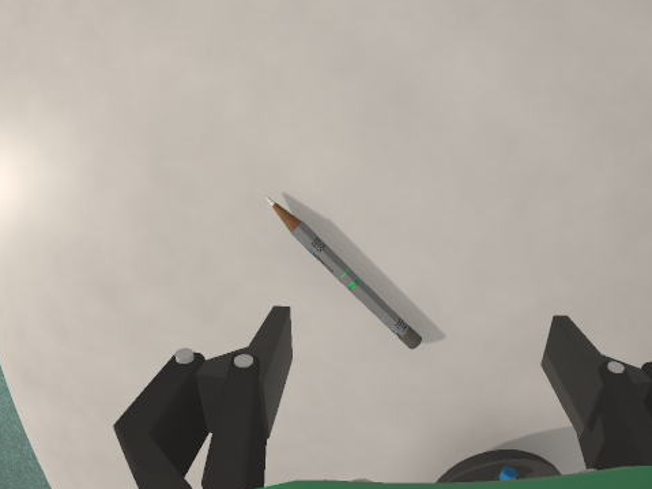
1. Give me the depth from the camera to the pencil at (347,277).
24.3cm.
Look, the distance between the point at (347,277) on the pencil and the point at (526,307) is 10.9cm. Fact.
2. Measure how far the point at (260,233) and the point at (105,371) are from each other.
17.8cm.
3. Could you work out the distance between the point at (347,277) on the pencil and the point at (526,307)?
10.9cm.
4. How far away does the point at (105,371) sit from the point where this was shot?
30.7cm.
